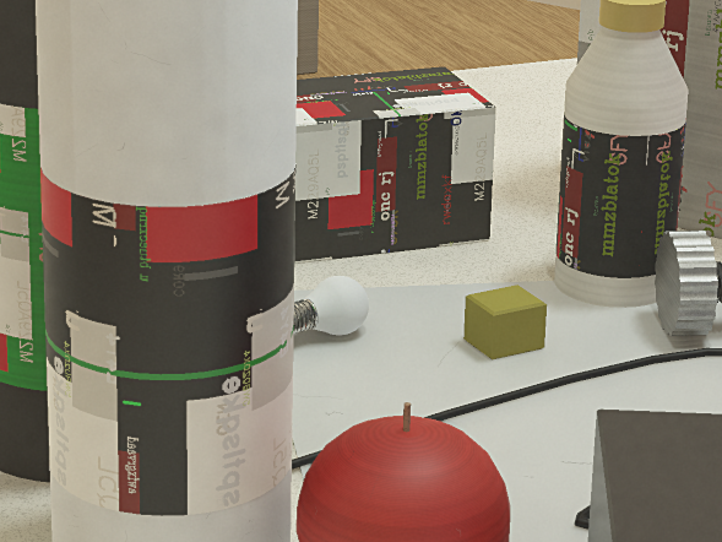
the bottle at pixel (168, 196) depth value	73.6 cm
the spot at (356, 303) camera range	100.4 cm
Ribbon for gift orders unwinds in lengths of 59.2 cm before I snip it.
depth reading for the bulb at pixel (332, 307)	100.2 cm
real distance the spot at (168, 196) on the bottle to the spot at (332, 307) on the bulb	27.4 cm
